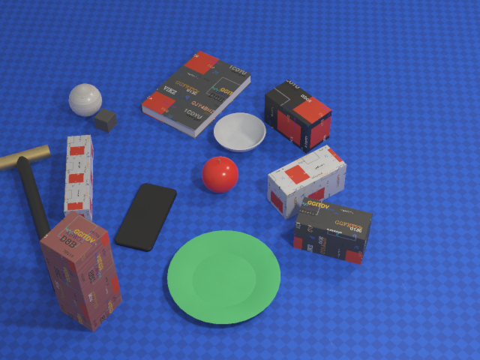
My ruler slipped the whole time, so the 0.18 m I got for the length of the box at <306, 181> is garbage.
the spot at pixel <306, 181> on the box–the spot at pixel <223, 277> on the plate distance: 0.23 m
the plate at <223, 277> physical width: 0.19 m
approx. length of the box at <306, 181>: 0.15 m
